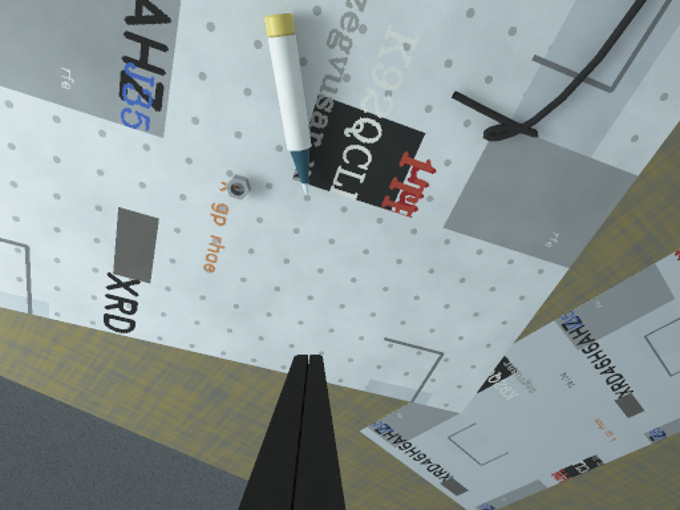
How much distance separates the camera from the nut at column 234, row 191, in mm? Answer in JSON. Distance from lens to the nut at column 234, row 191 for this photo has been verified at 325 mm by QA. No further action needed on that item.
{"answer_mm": 325}
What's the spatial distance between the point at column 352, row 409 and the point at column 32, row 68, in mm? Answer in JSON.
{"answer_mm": 428}
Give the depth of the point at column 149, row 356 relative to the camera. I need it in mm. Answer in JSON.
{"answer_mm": 421}
